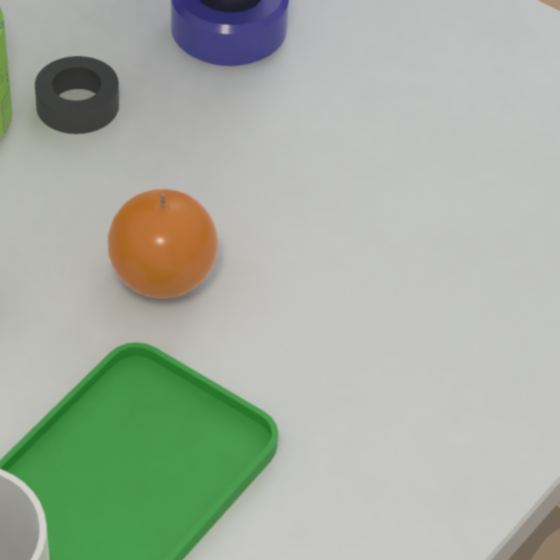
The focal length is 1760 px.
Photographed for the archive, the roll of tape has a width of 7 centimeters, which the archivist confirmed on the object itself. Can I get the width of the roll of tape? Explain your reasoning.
True size = 7.0 cm (your figure)
There's nothing to calculate: the width is 7.0 cm.
